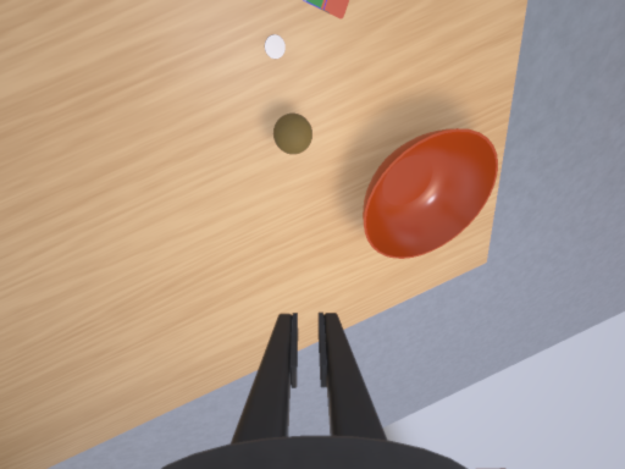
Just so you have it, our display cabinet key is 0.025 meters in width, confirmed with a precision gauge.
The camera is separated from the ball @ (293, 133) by 0.29 meters.
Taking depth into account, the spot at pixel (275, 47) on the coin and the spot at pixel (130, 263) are 0.29 meters apart.
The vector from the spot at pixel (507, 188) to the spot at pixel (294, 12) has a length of 1.91 meters.
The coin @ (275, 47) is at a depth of 0.27 meters.
